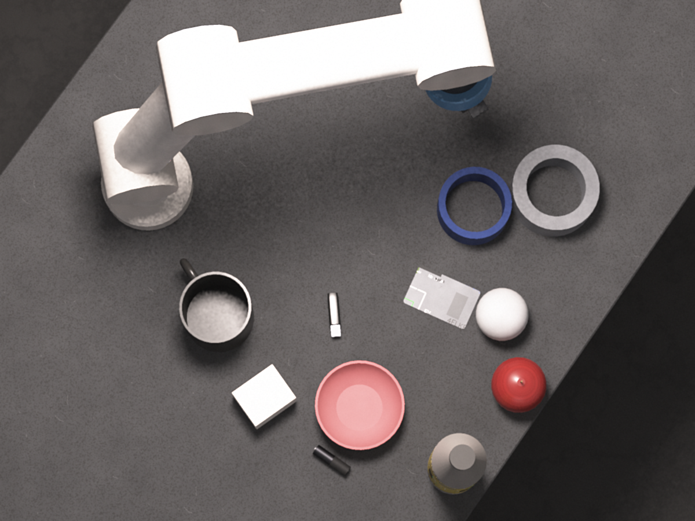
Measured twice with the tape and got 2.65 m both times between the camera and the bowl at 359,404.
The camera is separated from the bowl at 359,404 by 2.65 m.
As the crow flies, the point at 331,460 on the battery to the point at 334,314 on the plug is 0.19 m.
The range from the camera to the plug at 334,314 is 2.66 m.
